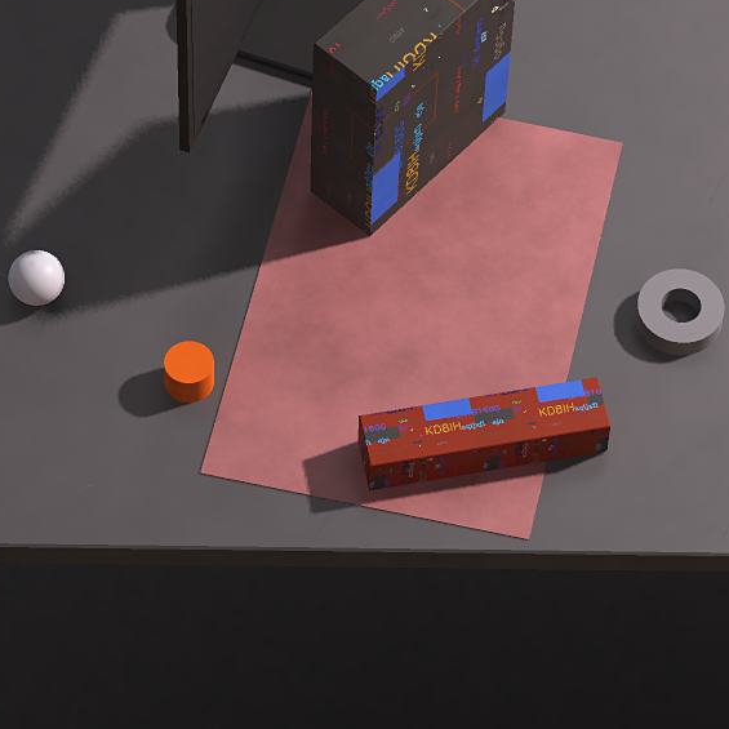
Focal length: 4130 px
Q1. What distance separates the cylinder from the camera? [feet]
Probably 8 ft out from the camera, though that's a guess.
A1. 10.4 ft

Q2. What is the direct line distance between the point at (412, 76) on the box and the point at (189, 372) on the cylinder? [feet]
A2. 0.9 ft

